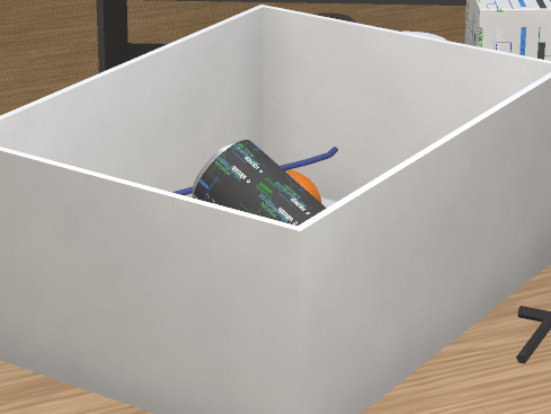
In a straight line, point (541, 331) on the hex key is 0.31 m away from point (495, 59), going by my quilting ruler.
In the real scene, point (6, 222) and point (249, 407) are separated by 0.29 m, point to point.
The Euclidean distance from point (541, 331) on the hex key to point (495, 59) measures 0.31 m.
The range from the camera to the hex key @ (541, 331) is 1.81 m.
